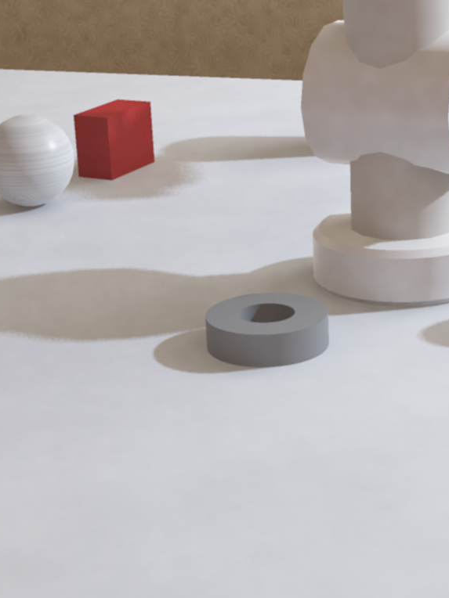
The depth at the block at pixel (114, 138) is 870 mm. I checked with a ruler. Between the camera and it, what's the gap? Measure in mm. 870
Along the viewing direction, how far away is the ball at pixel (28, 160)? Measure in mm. 799
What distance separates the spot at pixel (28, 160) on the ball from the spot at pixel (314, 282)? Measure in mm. 201
